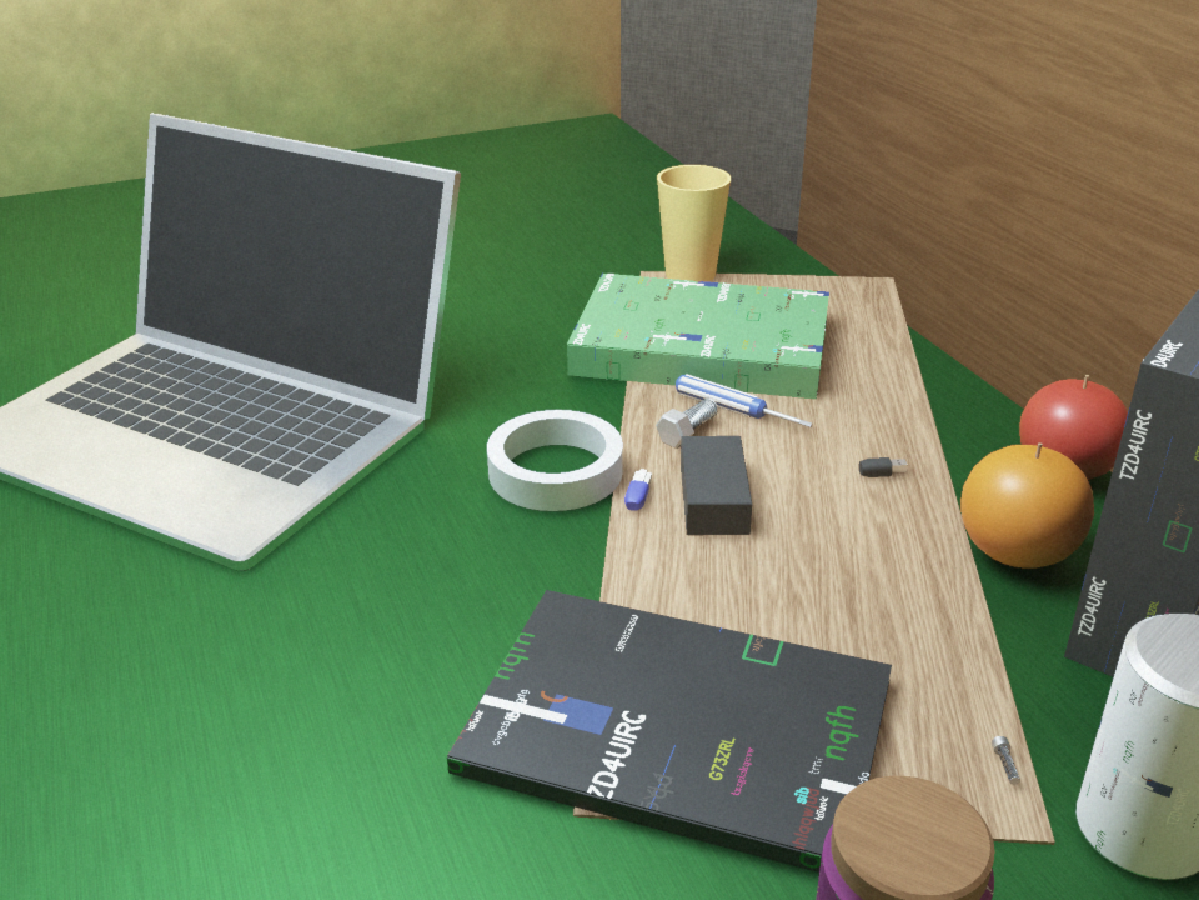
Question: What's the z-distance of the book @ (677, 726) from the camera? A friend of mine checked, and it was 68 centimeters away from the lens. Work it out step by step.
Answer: Depth = 68.0 cm (from the question)
Answer: 68.0 cm
